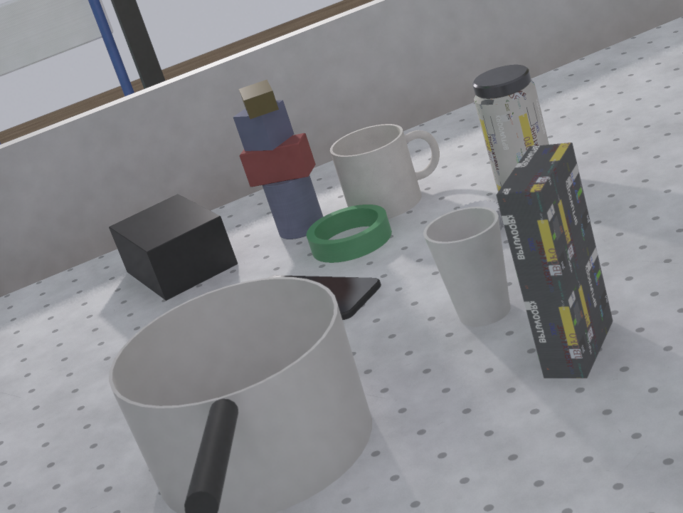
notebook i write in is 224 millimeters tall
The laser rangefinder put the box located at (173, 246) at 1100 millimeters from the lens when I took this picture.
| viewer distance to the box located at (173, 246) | 1100 millimeters |
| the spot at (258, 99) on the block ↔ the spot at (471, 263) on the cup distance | 309 millimeters |
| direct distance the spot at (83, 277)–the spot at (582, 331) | 590 millimeters |
